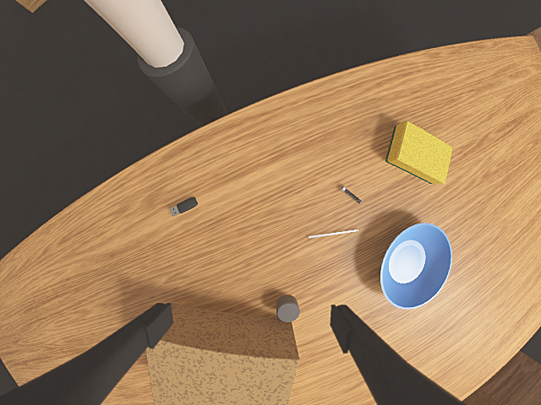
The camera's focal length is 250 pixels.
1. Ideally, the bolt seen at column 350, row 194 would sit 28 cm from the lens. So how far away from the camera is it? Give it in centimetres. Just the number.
33
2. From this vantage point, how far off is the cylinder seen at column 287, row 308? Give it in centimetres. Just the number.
31.4
